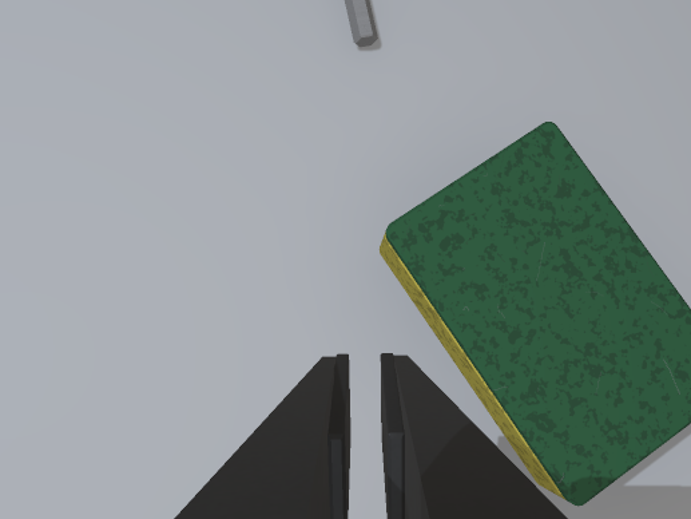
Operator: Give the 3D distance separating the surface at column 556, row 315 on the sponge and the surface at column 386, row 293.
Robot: ~61 mm
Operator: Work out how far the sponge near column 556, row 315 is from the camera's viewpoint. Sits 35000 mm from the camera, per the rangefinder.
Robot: I think there's been a mix-up: it looks like 191 mm, not 35000 mm.
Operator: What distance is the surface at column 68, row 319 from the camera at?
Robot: ~223 mm
